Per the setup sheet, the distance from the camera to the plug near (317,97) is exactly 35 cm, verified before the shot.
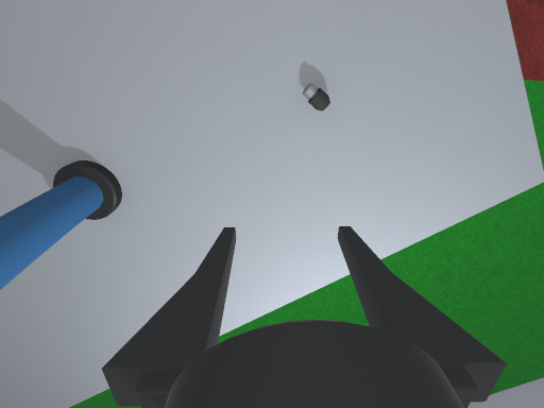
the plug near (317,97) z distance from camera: 35 cm
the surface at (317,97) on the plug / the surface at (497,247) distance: 160.7 cm
